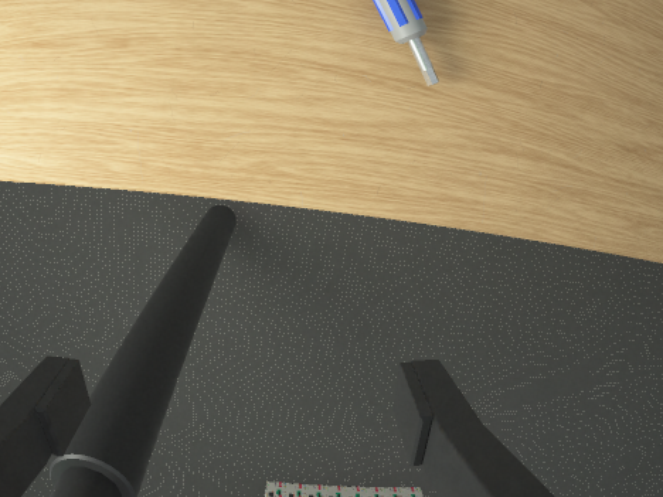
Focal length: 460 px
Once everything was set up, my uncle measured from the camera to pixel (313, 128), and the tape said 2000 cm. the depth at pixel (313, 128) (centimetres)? It looks closer to 28.5 cm, so I'd double-check that 2000 cm.
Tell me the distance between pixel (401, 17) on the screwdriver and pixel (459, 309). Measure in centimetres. ~127 cm
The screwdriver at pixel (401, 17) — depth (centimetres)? ~24.5 cm
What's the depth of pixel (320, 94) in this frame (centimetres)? ~27.8 cm
